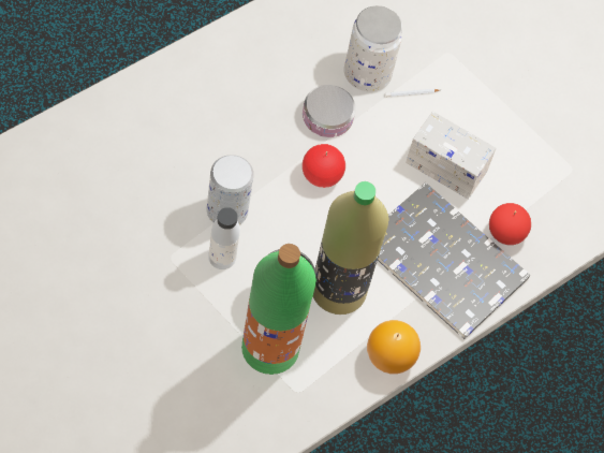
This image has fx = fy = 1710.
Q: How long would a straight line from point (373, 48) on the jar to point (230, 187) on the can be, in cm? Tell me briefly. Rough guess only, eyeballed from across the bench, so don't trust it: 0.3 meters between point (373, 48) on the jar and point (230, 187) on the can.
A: Roughly 35 centimetres in a straight line.
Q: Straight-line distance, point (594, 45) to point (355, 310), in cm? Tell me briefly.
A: approx 67 centimetres
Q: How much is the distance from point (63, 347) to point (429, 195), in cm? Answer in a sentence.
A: The distance is about 63 centimetres.
